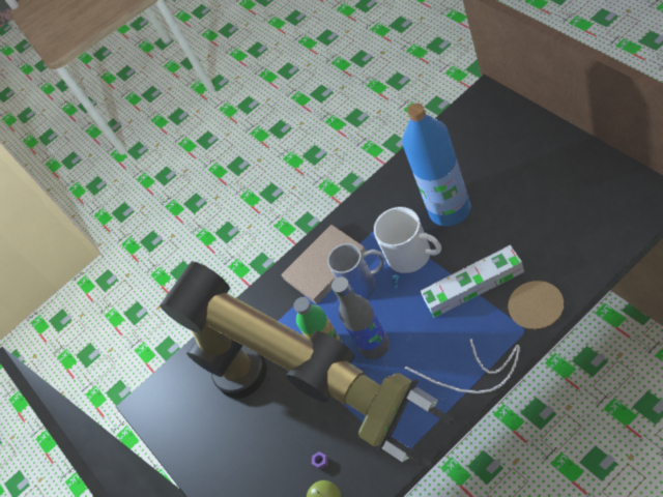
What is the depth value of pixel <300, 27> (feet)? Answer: about 11.1 feet
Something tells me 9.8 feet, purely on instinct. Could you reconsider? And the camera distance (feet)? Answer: about 11.1 feet
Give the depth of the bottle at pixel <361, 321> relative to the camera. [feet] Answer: about 5.5 feet
